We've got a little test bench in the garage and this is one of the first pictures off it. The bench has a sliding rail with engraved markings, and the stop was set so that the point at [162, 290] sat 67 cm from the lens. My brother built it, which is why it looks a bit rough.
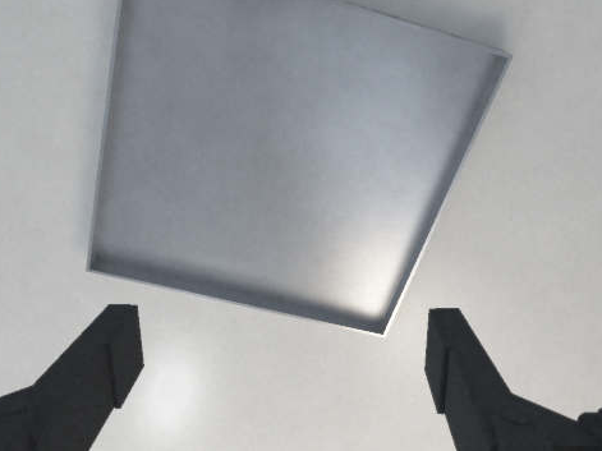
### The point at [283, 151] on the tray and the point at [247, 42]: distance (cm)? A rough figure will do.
11 cm

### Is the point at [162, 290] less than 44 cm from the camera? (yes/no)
No

